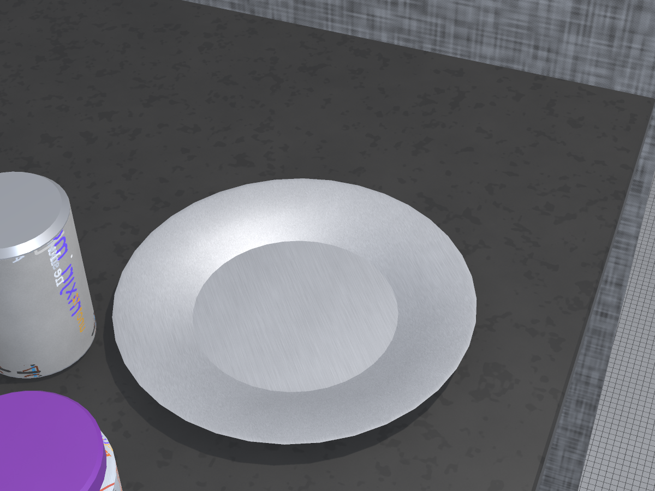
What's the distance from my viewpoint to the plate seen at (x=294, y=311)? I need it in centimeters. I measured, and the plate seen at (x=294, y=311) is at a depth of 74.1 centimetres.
No need to estimate: it's 74.1 centimetres.

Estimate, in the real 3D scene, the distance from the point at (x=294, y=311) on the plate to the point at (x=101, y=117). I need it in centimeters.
I get 25.9 centimetres.

